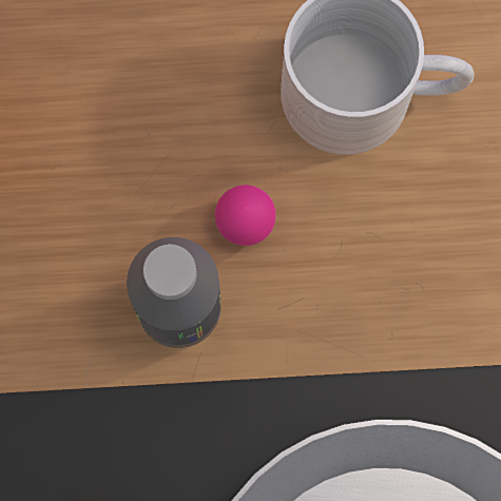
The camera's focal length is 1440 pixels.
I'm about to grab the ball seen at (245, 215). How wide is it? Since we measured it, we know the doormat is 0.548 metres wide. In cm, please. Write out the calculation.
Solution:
Depth ≈ 92.4 cm
Endpoints: (215, 215), (275, 215)
Apparent span = 275 - 215 = 60 px
True span = depth * apparent span / focal length = 92.4 * 60 / 1440 = 3.9 cm
